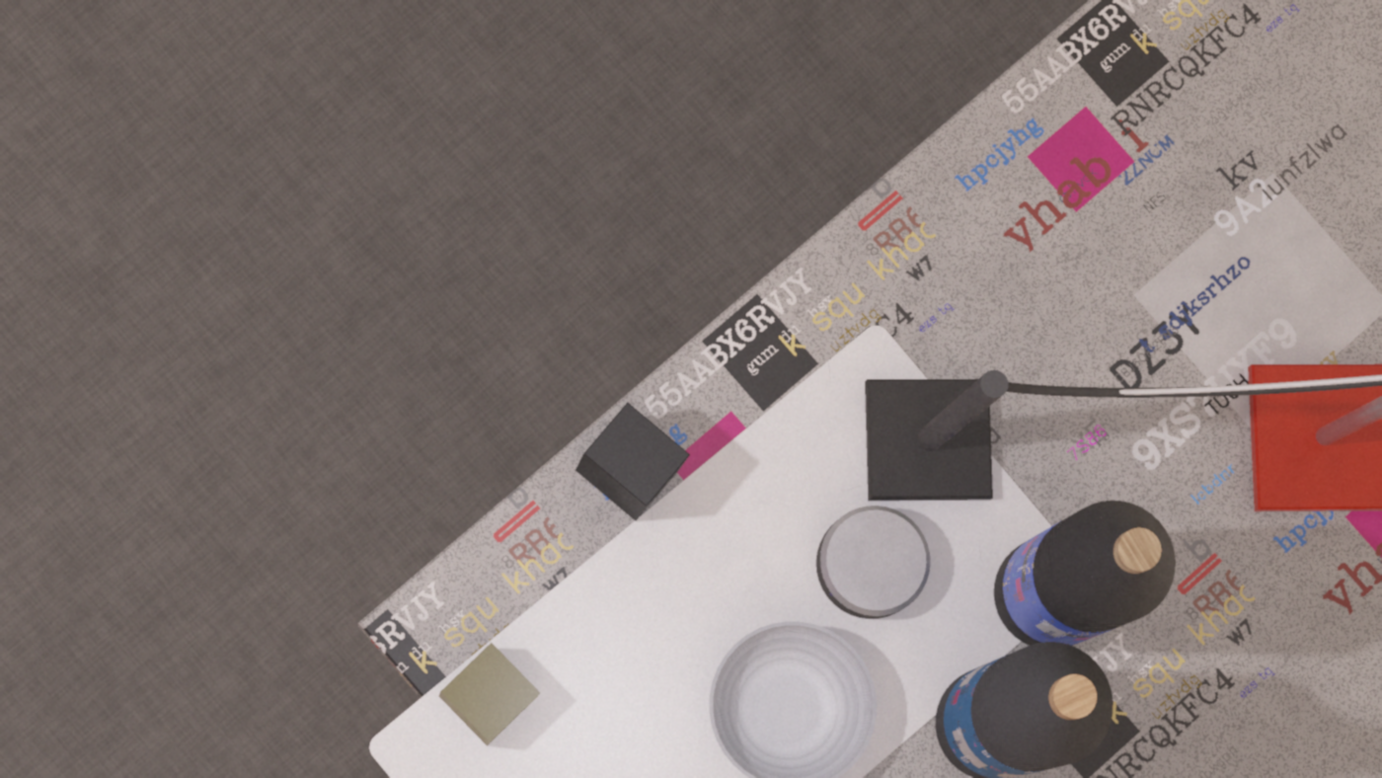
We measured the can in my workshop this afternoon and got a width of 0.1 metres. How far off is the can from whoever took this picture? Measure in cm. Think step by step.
Physical size = 10.0 cm (given)
Endpoints: (832, 602), (913, 522)
Apparent size = sqrt((913 - 832)**2 + (602 - 522)**2) = 114 px
Focal length ~ 3470 px
Distance from the camera = focal length * physical size / apparent size = 3470 * 10.0 / 114 = 304.4 cm
